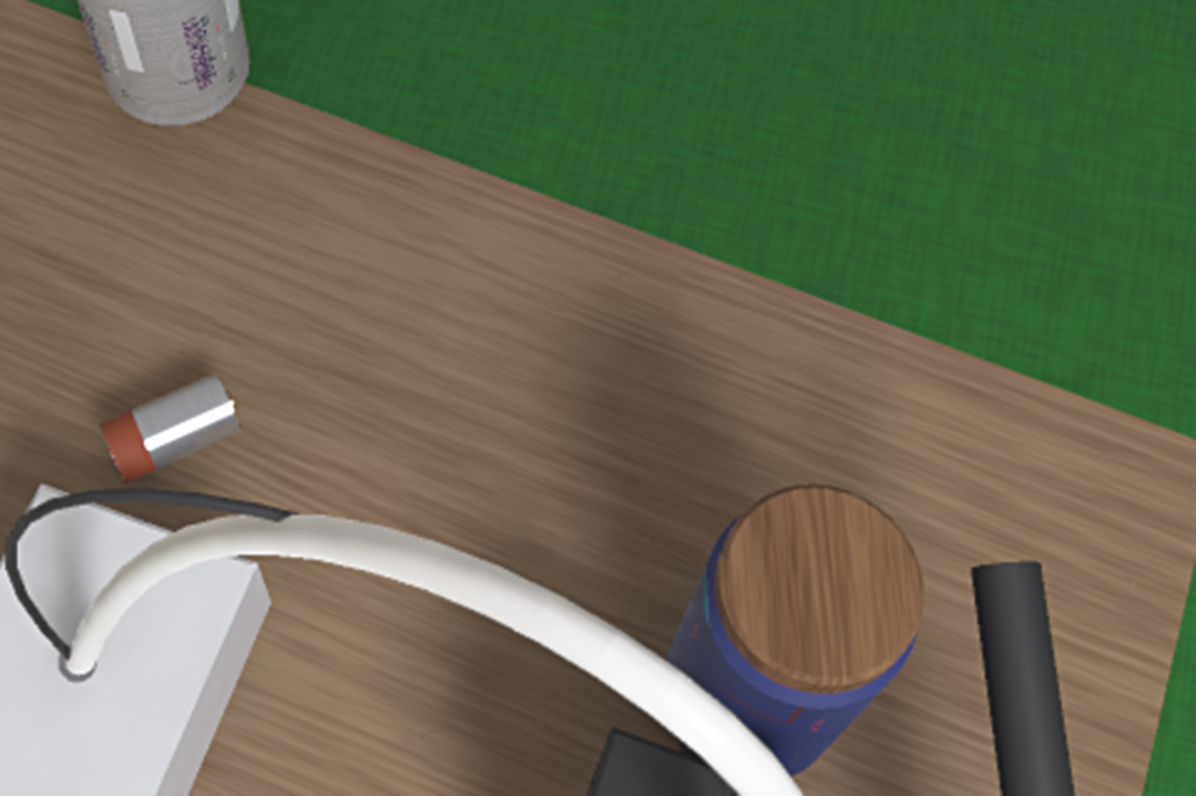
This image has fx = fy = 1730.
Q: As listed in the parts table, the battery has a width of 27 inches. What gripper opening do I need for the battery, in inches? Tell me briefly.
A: I think there's been a mix-up: it looks like 1 inch, not 27 inches.
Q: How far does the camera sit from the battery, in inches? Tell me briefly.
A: Estimated at 26.9 inches.
